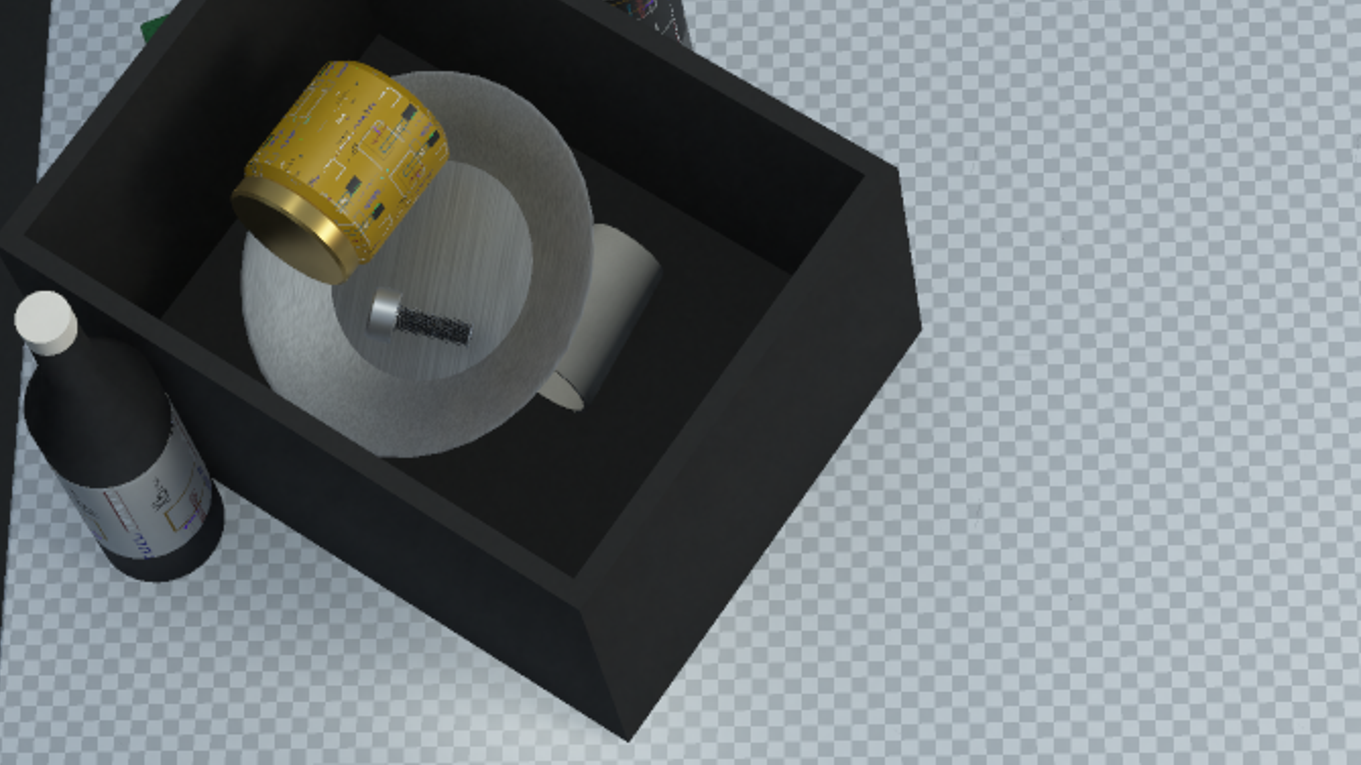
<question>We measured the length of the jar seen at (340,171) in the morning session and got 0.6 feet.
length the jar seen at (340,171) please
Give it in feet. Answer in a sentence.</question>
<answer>It's 0.6 feet long.</answer>
